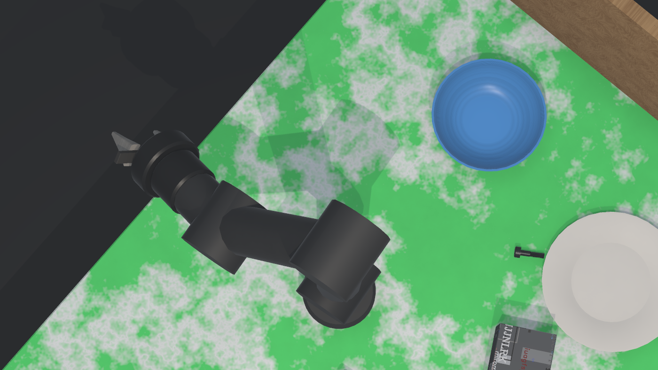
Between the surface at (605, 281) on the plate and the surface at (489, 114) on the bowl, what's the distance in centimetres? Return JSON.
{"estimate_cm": 28}
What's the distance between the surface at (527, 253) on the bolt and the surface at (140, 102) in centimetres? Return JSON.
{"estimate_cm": 105}
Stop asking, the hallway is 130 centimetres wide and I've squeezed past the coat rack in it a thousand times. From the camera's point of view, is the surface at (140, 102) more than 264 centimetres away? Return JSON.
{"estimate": true}
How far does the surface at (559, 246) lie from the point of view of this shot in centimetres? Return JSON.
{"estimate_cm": 242}
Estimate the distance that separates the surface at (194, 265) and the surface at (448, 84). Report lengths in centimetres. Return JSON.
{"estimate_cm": 43}
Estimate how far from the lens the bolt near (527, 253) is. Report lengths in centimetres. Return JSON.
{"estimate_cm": 242}
